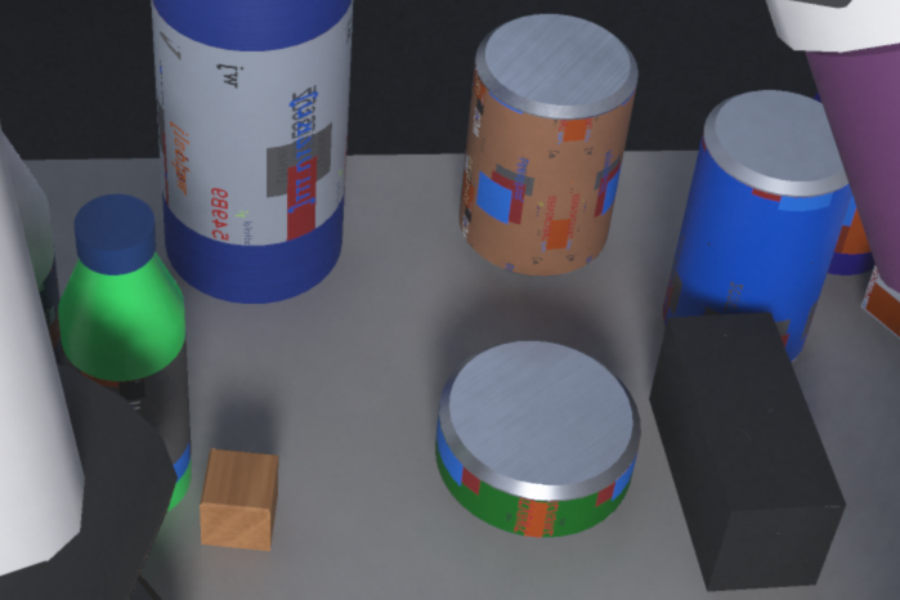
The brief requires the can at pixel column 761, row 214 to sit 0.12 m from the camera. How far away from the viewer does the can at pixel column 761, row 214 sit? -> 0.699 m
